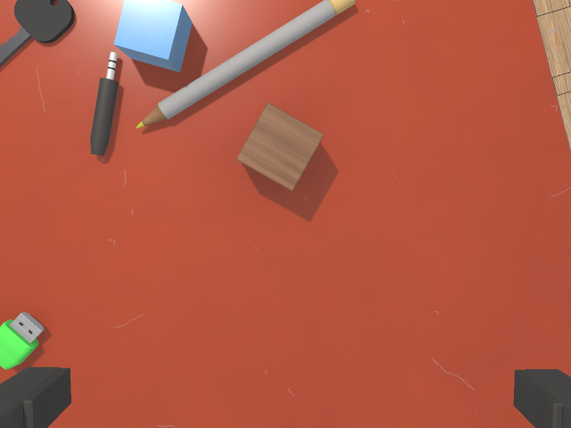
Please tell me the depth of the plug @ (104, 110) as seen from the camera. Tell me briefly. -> Around 235 millimetres.
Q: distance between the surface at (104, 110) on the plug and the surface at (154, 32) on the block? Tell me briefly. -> That's roughly 47 millimetres.
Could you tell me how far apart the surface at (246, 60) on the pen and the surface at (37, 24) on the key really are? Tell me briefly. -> Roughly 106 millimetres in a straight line.
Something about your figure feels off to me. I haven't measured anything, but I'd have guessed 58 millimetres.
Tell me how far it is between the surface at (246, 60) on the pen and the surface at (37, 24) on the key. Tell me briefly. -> approx 106 millimetres
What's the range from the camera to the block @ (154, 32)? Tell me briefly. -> 216 millimetres.
